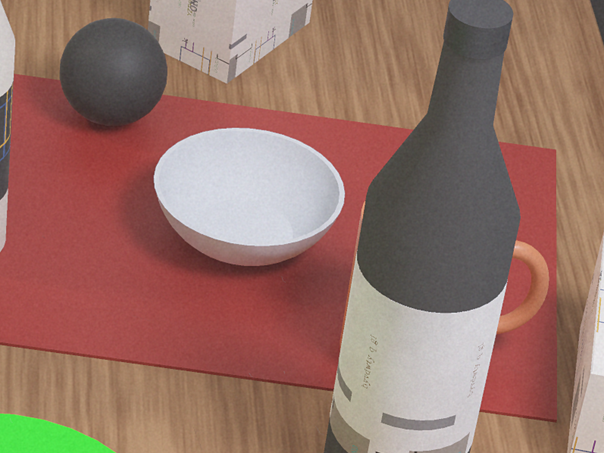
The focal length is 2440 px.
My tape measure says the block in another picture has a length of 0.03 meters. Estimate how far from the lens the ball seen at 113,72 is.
Somewhere near 1.47 meters.
